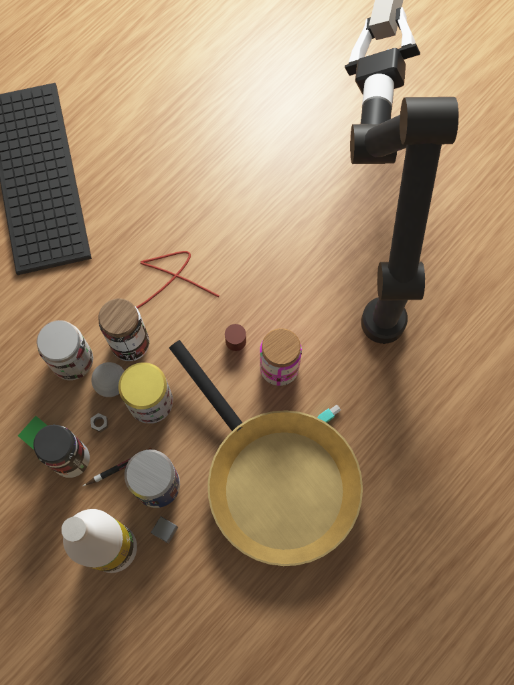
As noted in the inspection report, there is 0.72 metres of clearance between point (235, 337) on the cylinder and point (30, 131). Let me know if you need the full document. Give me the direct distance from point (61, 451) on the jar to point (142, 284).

0.47 metres.

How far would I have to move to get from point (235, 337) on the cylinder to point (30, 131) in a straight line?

0.72 metres.

